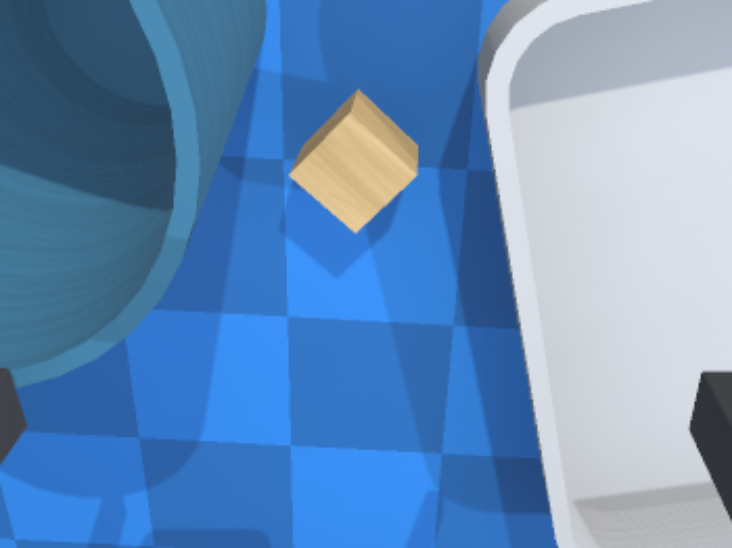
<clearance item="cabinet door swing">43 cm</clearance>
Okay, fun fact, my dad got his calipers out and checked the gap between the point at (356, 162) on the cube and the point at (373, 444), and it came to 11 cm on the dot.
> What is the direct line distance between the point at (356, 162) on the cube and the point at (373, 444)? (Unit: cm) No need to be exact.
11 cm.
